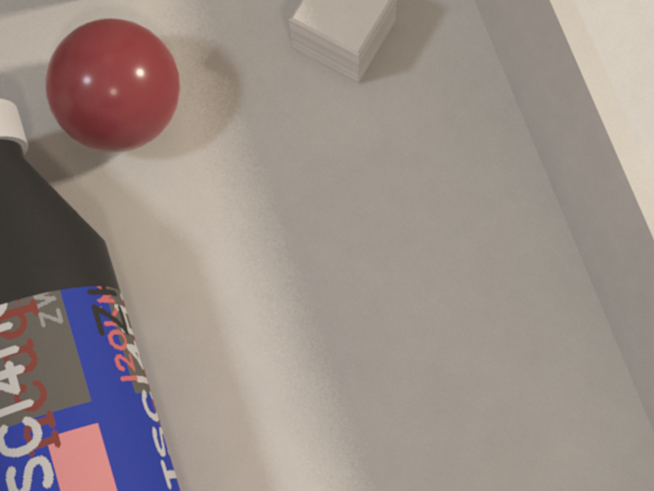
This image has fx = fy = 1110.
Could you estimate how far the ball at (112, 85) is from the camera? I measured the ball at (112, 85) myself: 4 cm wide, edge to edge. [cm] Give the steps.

Real size: about 4.0 cm (given)
Opposite edges: (46, 85), (180, 85)
Apparent size = 180 - 46 = 134 px
Depth = focal length * real size / apparent size = 1110 * 4.0 / 134 = 33.1 cm
